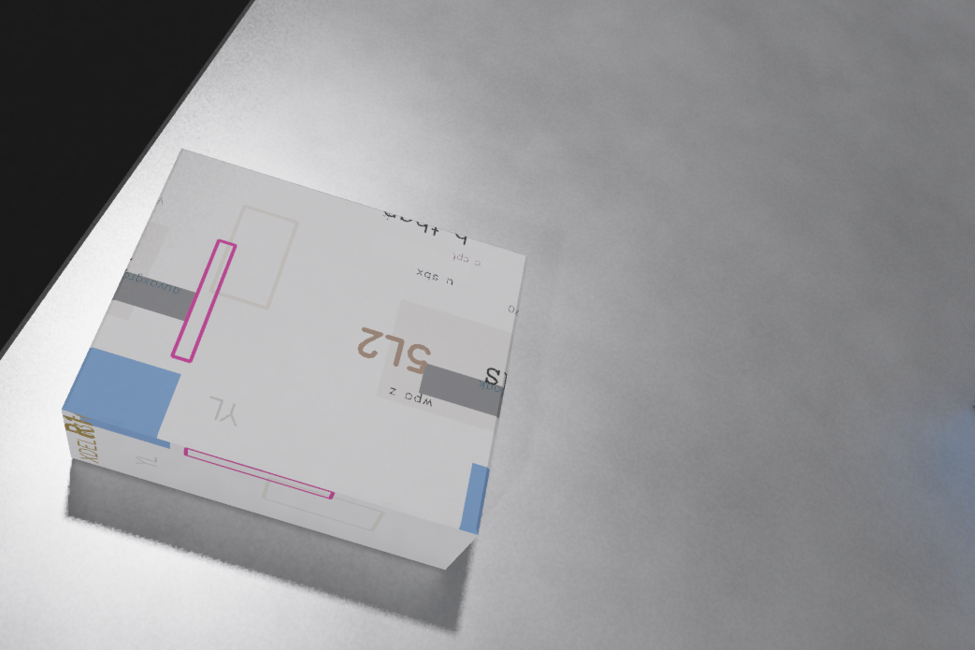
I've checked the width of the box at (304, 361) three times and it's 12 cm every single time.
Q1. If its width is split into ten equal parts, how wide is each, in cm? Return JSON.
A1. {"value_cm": 1.2}

